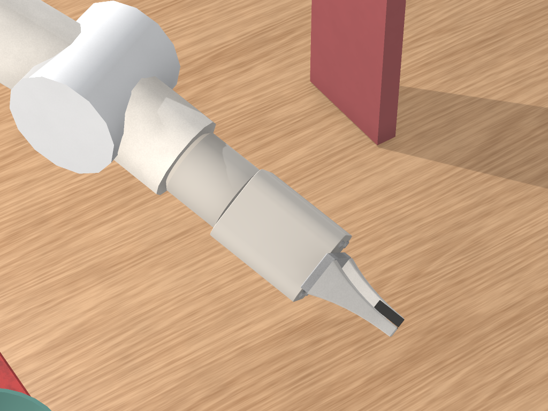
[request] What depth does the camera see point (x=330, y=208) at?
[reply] 227.4 cm.
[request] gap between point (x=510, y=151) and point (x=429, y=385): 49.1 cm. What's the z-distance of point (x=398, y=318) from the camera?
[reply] 90.7 cm.
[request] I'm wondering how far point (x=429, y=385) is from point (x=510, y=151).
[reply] 49.1 cm.
